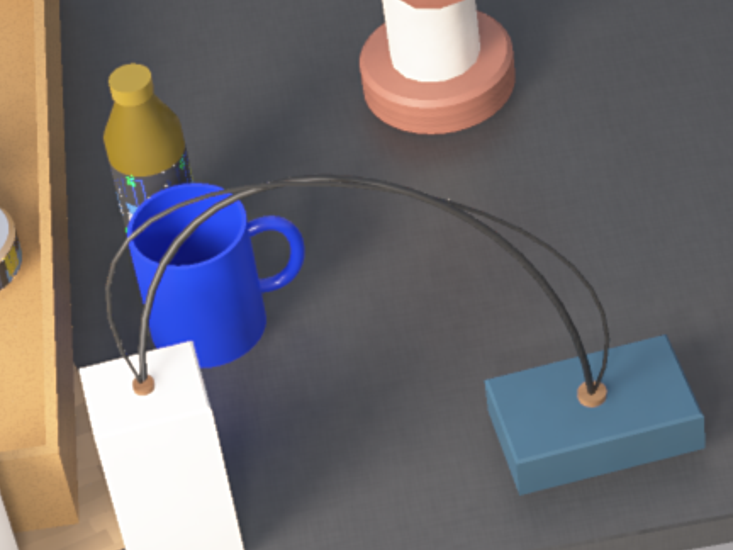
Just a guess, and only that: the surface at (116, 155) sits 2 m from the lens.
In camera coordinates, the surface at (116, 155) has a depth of 1.91 m.
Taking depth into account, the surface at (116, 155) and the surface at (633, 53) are 0.44 m apart.
